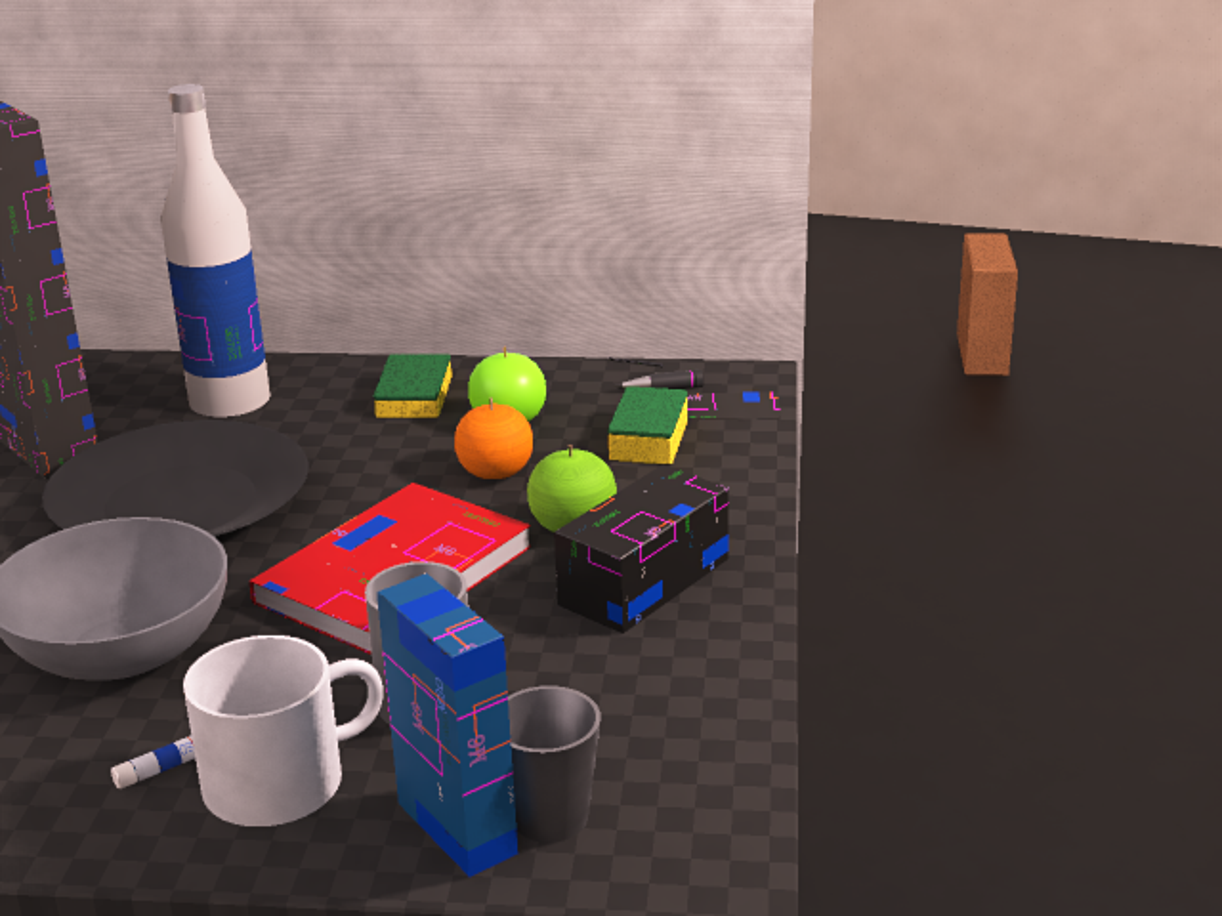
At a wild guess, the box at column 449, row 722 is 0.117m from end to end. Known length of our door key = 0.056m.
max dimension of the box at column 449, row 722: 0.179m
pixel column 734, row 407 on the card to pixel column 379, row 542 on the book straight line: 0.398m
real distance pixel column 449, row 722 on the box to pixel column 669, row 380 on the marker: 0.684m
